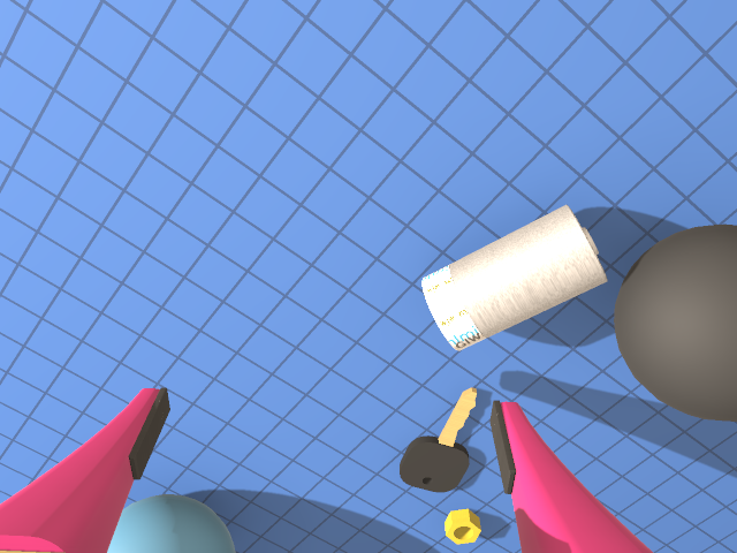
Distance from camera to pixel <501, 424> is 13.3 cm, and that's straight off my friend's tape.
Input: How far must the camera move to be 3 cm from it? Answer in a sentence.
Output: That comes to 10.3 cm.
